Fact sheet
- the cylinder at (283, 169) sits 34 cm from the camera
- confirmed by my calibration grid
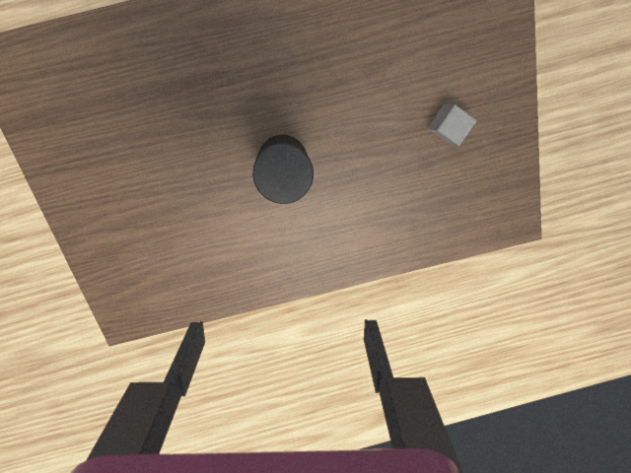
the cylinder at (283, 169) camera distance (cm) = 34
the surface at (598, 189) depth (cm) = 46.7
